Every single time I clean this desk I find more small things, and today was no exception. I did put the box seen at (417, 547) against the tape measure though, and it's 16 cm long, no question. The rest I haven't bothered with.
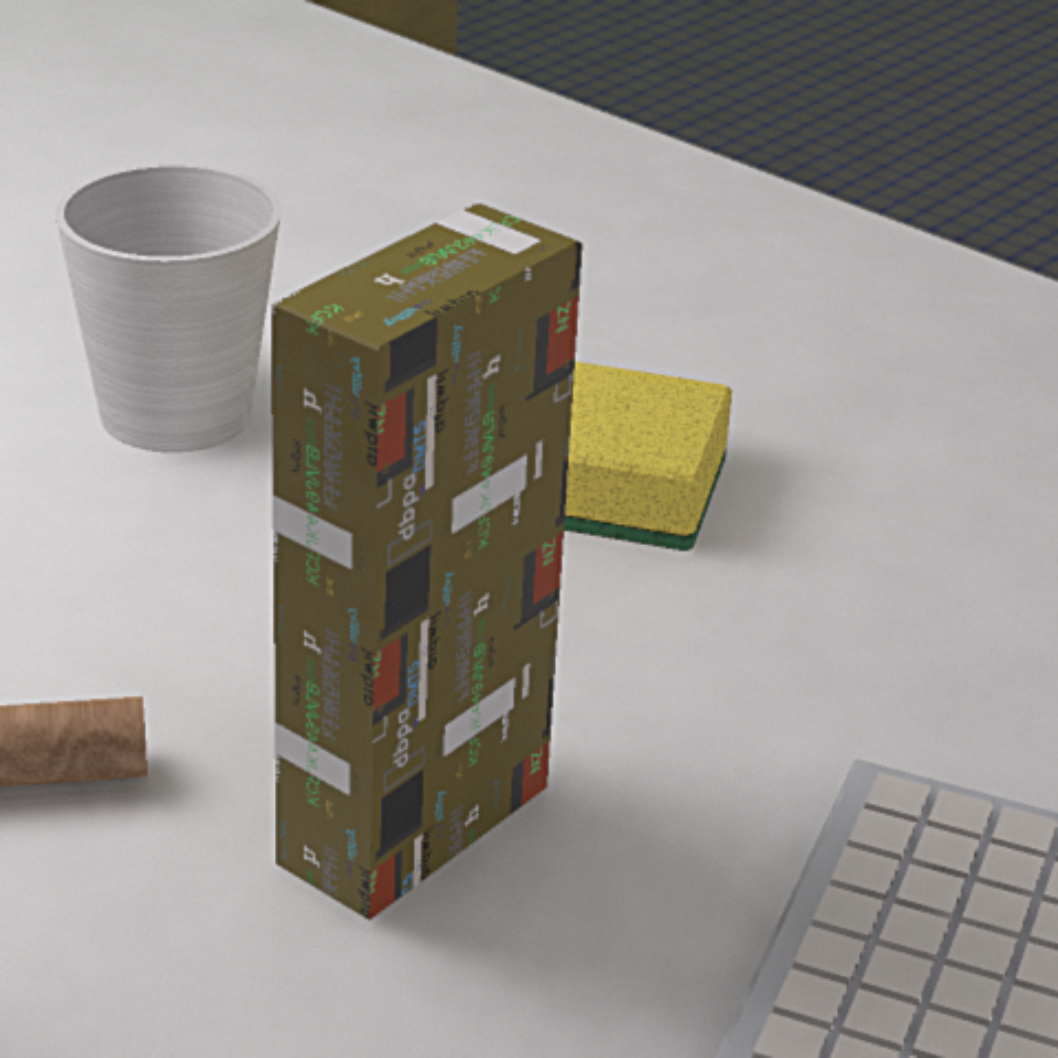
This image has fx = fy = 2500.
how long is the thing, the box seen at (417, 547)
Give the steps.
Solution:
True size = 16.0 cm, as given
Answer: 16.0 cm
